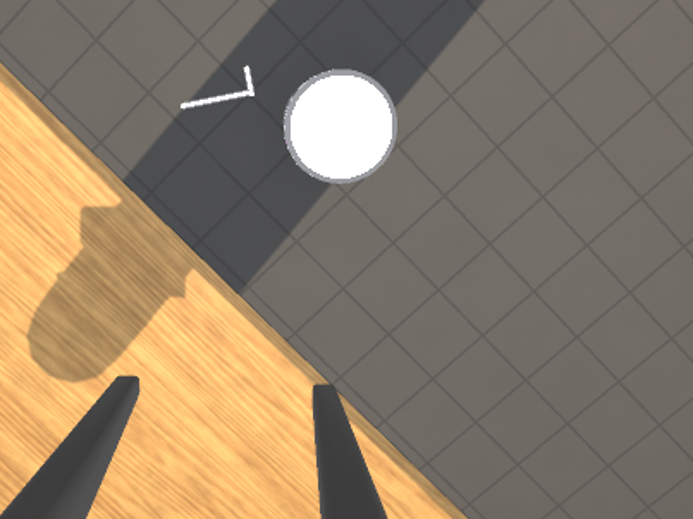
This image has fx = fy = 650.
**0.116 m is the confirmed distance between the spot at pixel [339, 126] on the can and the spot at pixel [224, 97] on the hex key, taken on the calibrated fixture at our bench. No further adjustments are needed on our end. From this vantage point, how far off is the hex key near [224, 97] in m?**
0.431

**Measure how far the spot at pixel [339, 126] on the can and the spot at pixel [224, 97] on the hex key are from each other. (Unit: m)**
0.116

